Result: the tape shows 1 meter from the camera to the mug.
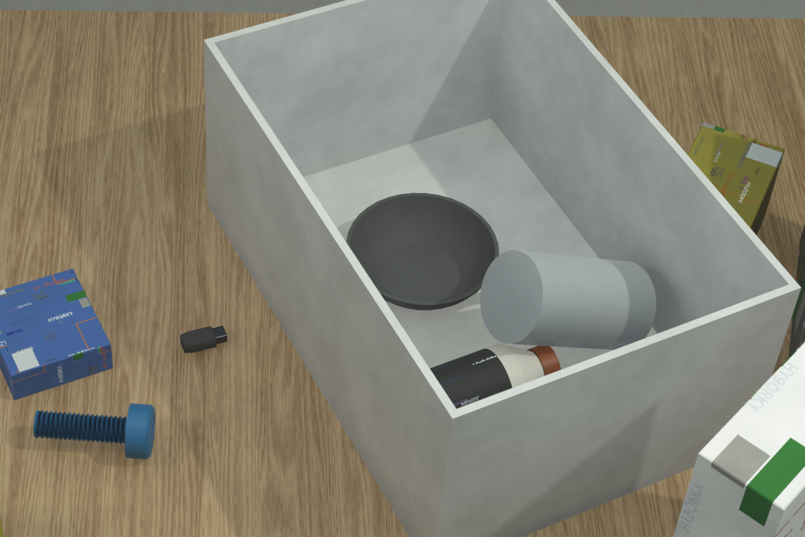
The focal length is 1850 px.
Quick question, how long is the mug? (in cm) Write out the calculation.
Depth = 100.0 cm (from the question)
Endpoints: (480, 295), (655, 306)
Apparent span = √((655 − 480)² + (306 − 295)²) = 175 px
Real span = depth × apparent span ÷ focal length = 100.0 × 175 ÷ 1850 = 9.5 cm
